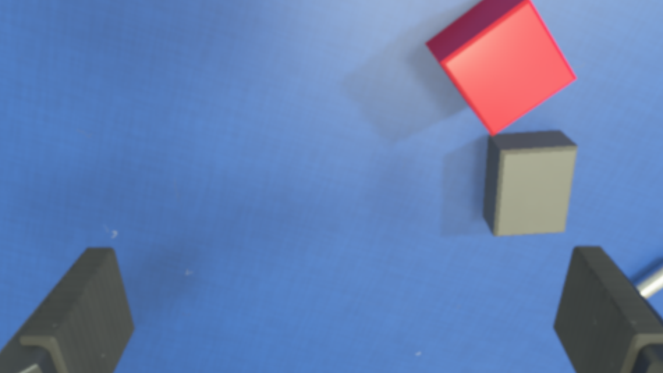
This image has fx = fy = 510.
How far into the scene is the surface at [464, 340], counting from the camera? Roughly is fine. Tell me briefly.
It's roughly 25 cm from the lens.
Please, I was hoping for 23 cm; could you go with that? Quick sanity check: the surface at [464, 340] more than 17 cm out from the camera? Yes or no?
Yes
